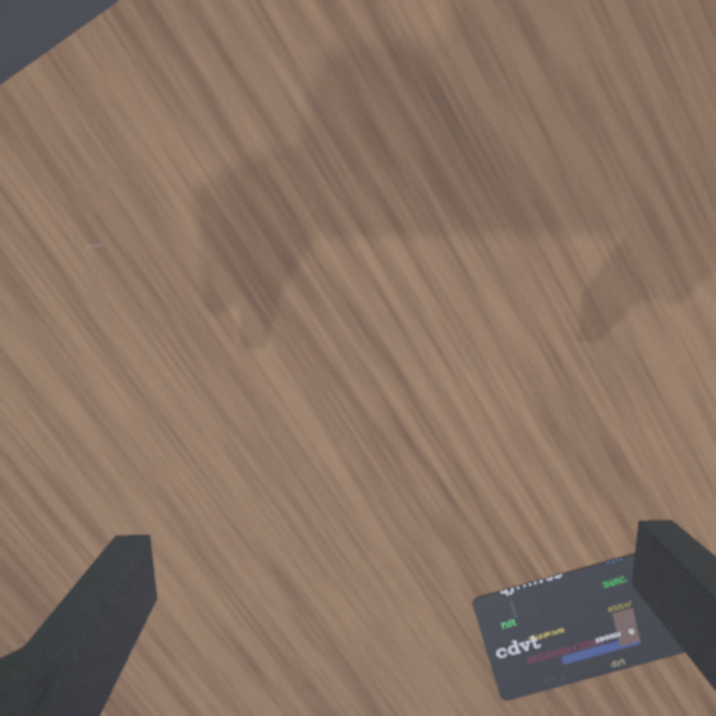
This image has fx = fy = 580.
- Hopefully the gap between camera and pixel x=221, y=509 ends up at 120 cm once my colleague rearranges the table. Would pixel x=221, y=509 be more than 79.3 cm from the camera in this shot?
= no
